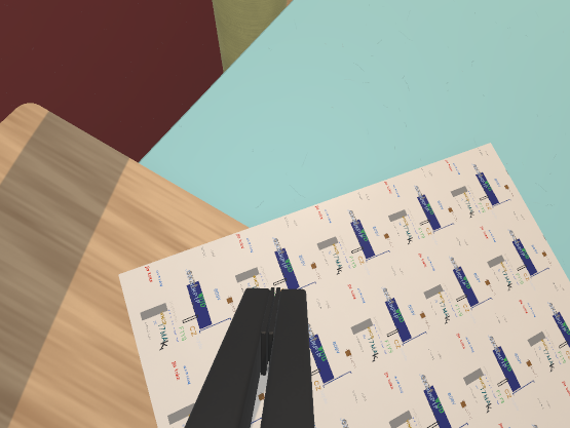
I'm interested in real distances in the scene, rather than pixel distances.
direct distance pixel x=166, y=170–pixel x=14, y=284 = 4 inches
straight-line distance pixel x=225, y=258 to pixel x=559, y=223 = 11 inches
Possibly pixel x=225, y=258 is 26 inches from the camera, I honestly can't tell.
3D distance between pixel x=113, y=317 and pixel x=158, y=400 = 2 inches
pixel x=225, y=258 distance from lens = 7 inches
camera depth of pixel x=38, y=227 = 6 inches
